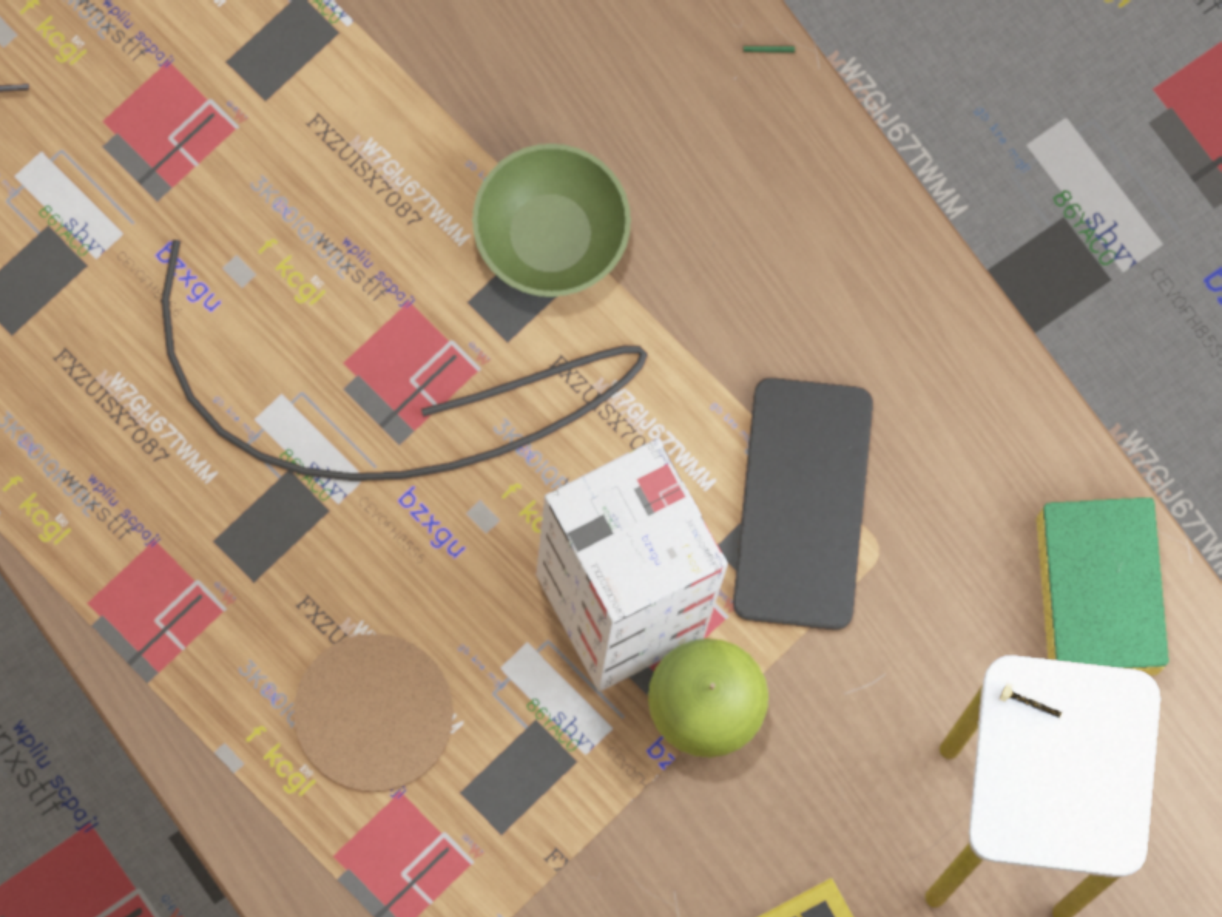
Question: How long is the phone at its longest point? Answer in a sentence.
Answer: Along its longest axis, the phone measures 14 cm.

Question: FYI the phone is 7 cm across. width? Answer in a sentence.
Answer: The true width of the phone is 7 cm.

